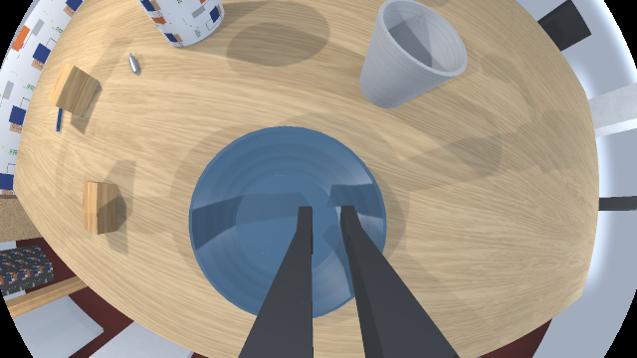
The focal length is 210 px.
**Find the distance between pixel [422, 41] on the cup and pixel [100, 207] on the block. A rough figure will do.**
33 centimetres

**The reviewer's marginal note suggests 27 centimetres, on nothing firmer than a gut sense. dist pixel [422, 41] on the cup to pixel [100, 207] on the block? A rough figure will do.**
33 centimetres

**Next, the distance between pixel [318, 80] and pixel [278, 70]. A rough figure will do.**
4 centimetres

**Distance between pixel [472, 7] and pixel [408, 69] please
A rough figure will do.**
37 centimetres

